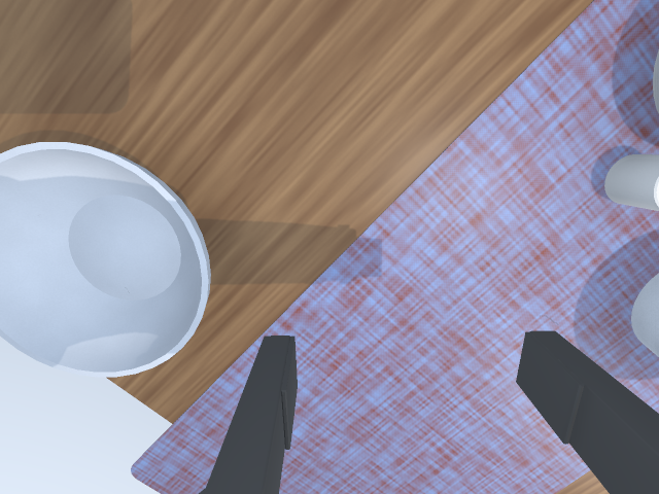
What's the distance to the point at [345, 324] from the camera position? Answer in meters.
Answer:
0.205 metres
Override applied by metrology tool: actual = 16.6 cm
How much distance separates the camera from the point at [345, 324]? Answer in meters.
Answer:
0.166 metres
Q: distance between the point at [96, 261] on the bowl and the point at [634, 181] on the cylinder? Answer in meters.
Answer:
0.231 metres
